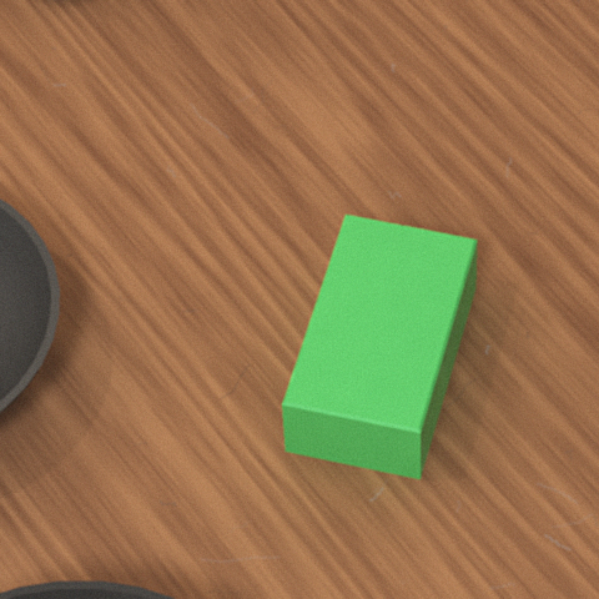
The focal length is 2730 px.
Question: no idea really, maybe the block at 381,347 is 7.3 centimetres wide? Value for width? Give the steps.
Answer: Distance from the camera: about 95.3 cm
Opposite edges: (309, 324), (452, 366)
Size in pixels = sqrt((452 - 309)^2 + (366 - 324)^2) = 149 px
Actual size = distance from the camera * size in pixels / focal length = 95.3 * 149 / 2730 = 5.2 cm
